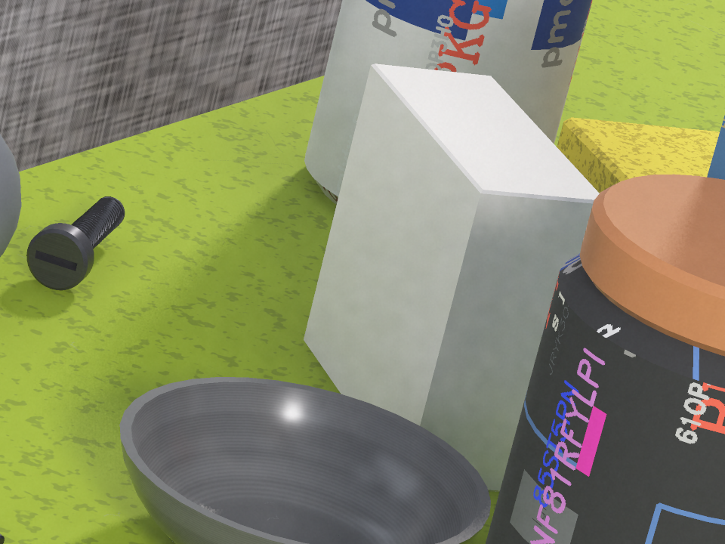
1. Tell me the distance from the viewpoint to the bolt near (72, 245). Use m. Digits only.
1.053
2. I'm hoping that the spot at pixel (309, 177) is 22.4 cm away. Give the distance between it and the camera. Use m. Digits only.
1.195
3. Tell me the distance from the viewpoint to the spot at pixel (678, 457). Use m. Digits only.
0.767
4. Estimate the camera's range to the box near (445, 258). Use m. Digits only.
0.975
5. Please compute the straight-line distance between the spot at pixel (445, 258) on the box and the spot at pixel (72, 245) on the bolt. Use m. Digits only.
0.132
